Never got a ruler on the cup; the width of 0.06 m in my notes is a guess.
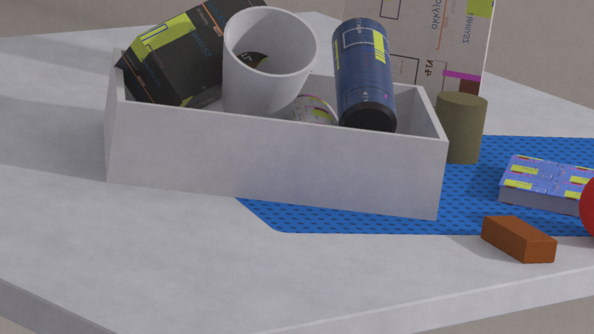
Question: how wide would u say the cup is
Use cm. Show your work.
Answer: Distance from the camera ~ 266.1 cm
Opposite edges: (223, 56), (312, 67)
Apparent size = sqrt((312 - 223)**2 + (67 - 56)**2) = 90 px
Focal length ~ 2960 px
Actual size = distance from the camera * apparent size / focal length = 266.1 * 90 / 2960 = 8.1 cm
